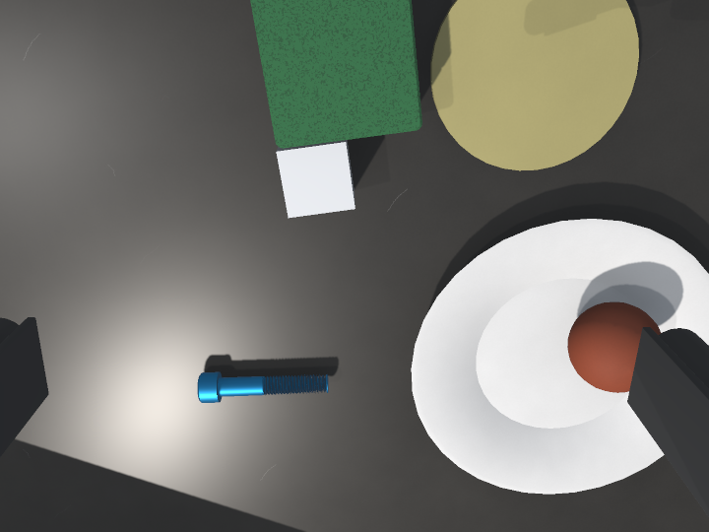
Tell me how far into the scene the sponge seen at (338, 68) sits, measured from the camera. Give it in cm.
25.4
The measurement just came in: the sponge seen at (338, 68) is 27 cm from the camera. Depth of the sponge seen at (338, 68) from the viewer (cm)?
27
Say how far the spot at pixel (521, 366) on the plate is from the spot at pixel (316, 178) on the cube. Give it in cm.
16
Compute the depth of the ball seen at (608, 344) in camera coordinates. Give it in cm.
31.1
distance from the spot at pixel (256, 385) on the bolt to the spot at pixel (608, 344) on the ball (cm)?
18.1
